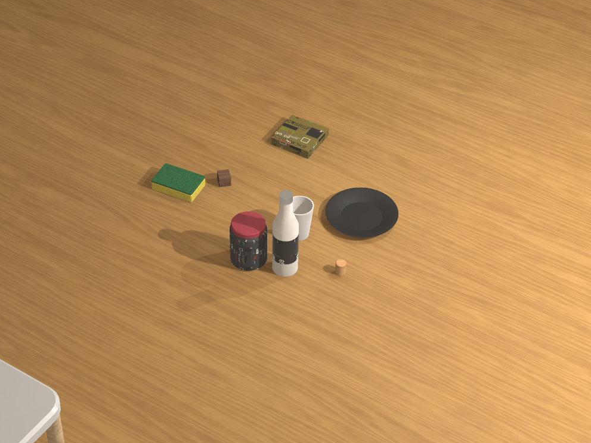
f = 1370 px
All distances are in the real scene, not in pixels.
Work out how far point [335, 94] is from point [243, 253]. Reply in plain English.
Straight-line distance, point [335, 94] to point [243, 253]: 71 cm.
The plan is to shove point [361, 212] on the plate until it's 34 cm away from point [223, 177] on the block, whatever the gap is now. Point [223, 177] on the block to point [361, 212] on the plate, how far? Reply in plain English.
Going straight from point [223, 177] on the block to point [361, 212] on the plate covers 35 cm.
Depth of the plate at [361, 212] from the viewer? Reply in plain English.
In camera coordinates, the plate at [361, 212] has a depth of 334 cm.
